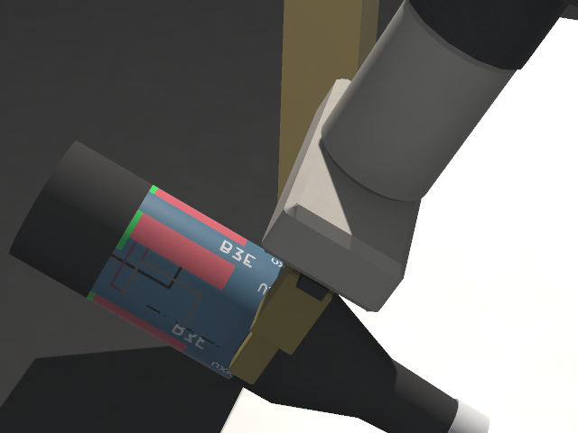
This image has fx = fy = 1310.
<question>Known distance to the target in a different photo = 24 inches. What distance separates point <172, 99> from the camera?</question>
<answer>107 inches, roughly.</answer>
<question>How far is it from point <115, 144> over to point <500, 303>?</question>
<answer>It comes to 64.8 inches.</answer>
